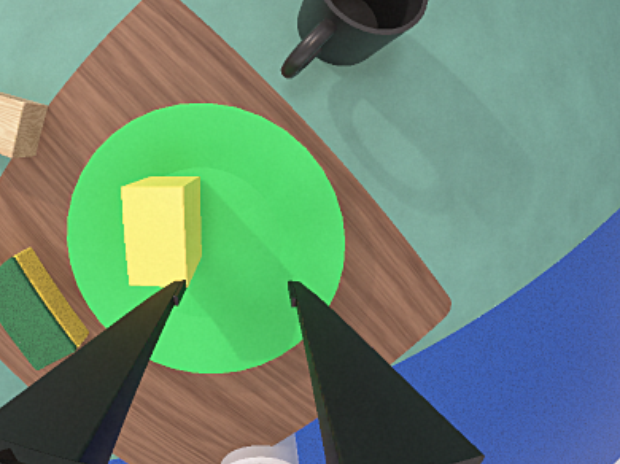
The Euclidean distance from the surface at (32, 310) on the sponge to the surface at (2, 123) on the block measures 15.5 centimeters.
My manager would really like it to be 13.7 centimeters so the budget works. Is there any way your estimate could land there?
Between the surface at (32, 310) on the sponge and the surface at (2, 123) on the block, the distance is 15.5 centimeters.
